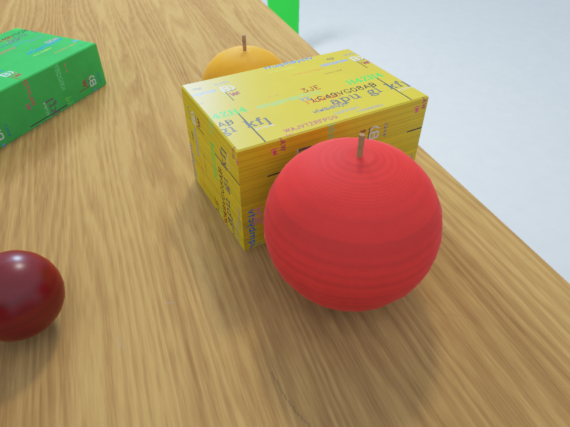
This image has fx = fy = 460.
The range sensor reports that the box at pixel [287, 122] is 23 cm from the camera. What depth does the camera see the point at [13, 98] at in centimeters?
32.8
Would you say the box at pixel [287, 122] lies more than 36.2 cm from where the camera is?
Nope
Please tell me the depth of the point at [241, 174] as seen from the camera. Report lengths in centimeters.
22
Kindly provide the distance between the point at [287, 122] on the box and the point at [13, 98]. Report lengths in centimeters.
21.9
